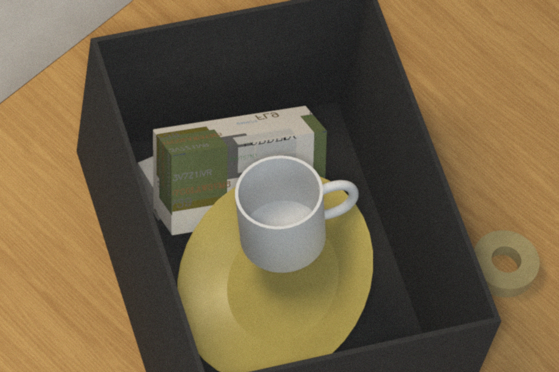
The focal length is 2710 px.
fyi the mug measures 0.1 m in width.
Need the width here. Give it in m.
It's 0.1 m, as stated.
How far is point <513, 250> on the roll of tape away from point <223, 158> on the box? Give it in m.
I get 0.35 m.
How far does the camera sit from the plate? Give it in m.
Depth: 2.81 m.
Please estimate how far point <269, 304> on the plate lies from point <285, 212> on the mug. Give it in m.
It comes to 0.1 m.
